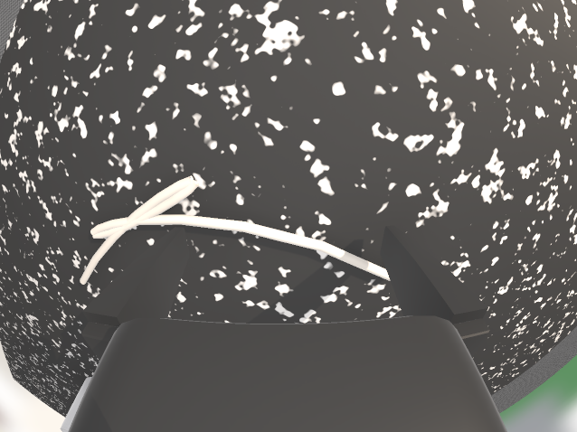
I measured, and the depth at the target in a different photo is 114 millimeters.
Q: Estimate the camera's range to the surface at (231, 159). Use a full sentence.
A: The depth of the surface at (231, 159) is 122 millimeters.
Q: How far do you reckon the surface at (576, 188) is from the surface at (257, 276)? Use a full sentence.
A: Going straight from the surface at (576, 188) to the surface at (257, 276) covers 223 millimeters.
